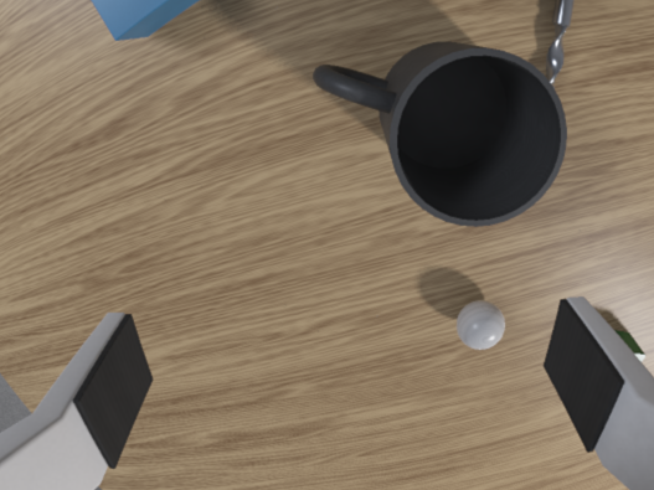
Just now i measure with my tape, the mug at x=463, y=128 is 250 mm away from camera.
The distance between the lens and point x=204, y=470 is 417 mm.
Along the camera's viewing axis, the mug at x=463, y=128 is 250 mm out.
